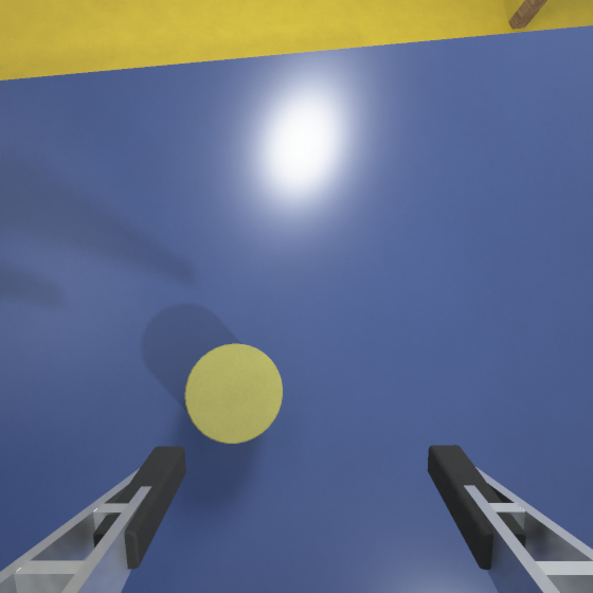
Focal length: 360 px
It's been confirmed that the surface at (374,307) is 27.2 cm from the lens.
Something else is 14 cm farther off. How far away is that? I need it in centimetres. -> 41.2 cm.
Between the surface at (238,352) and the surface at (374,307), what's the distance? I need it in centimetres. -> 11.8 cm.
